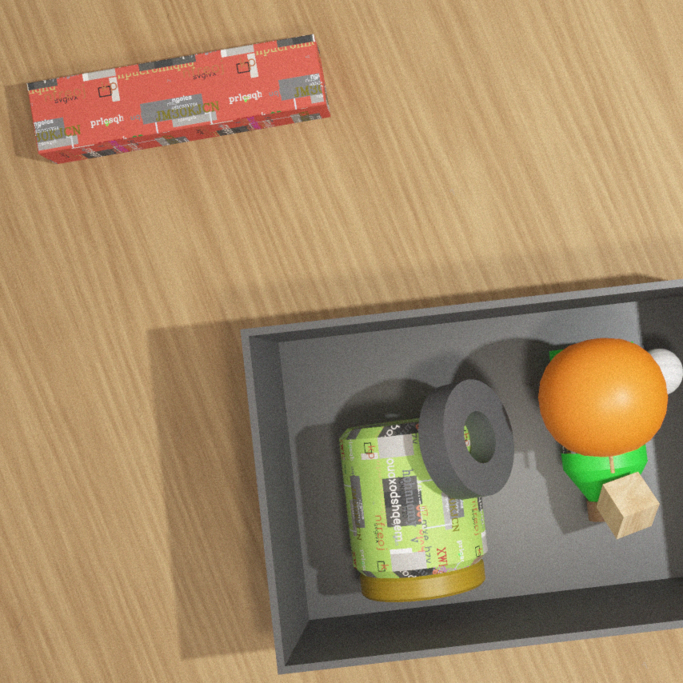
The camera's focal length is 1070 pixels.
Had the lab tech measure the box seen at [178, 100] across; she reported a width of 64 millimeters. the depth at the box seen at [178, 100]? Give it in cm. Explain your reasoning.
True size = 6.4 cm (your figure)
Edges: (171, 58), (185, 141)
Size in the image = √((185 − 171)² + (141 − 58)²) = 84 px
Distance from the camera = focal length × true size / size in the image = 1070 × 6.4 / 84 = 81.5 cm
